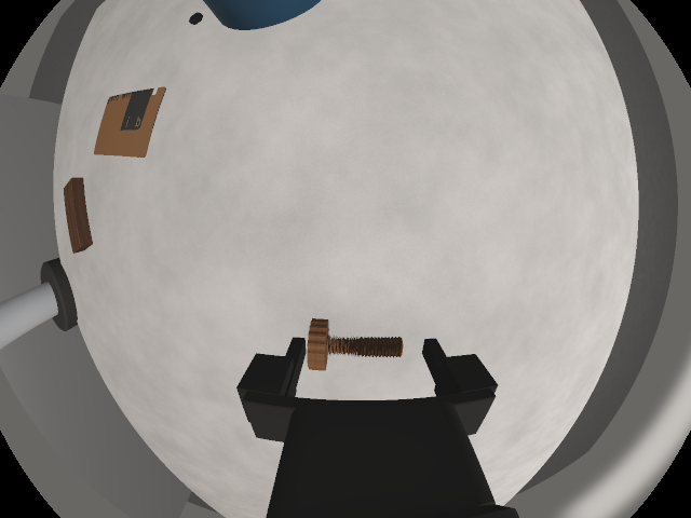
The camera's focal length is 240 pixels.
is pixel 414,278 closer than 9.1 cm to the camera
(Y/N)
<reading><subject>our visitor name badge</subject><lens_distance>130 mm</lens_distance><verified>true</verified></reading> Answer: N
